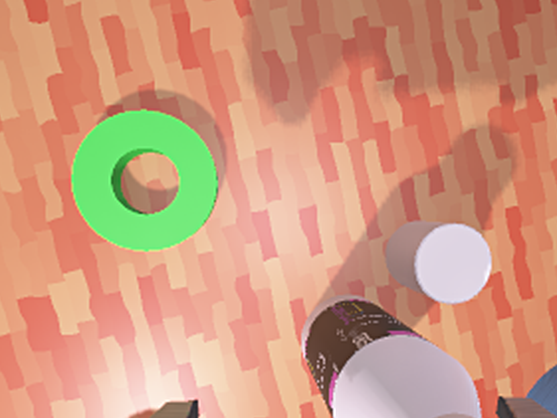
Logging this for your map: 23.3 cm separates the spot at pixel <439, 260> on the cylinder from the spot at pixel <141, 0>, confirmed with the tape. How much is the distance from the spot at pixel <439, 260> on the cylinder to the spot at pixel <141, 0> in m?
Straight line: 0.233 metres.

